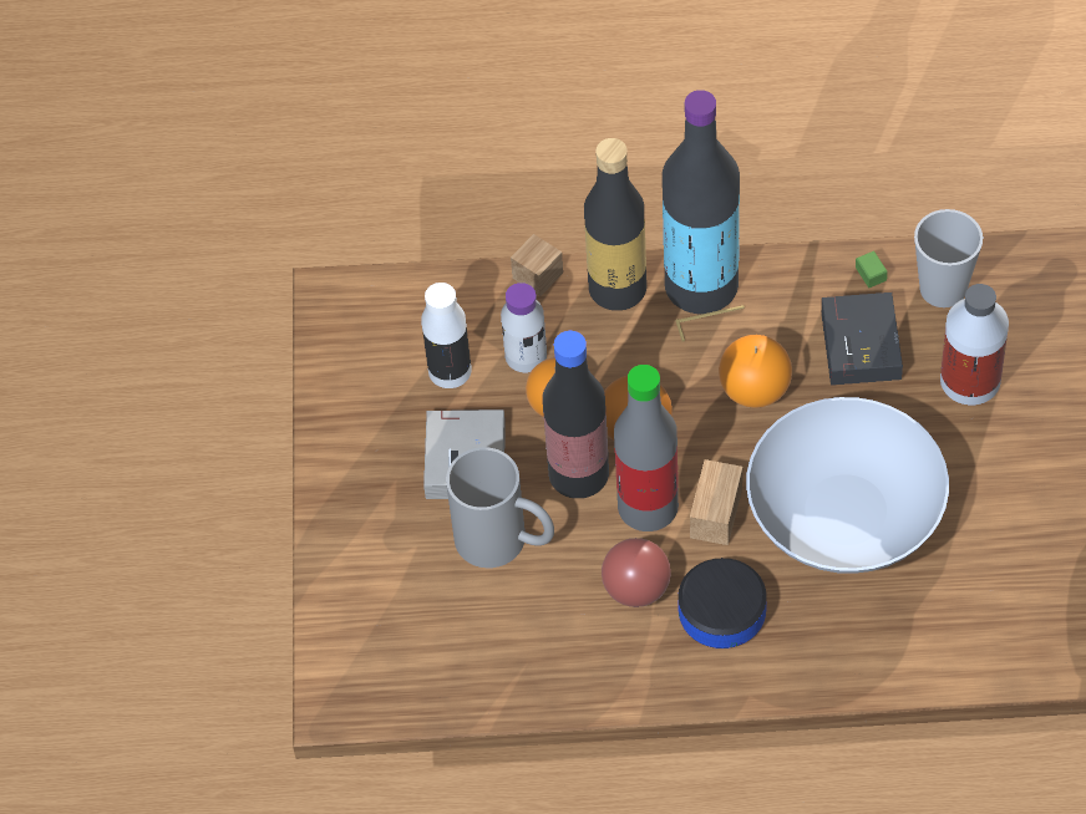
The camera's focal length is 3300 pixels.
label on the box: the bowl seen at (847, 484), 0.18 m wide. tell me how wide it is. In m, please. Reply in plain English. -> From what you told me, 0.18 metres.
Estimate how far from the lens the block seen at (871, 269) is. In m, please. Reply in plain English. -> The camera is 3.23 metres from the block seen at (871, 269).
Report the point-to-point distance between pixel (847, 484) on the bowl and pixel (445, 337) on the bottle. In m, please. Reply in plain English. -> 0.4 metres
